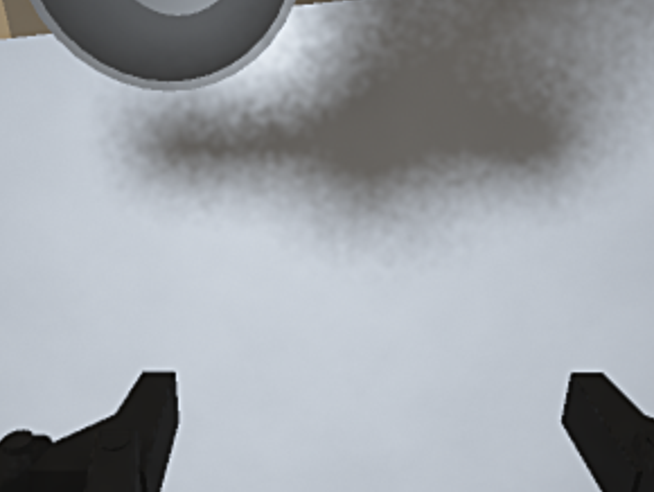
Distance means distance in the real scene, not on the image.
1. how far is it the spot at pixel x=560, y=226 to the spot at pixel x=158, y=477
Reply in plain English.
That's roughly 208 millimetres.
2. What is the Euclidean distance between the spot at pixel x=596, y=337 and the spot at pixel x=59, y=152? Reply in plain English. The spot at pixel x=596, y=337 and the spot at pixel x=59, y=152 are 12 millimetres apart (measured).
12 millimetres can't be right. It looks like about 237 millimetres.
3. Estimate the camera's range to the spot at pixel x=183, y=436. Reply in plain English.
Looks like 301 millimetres.
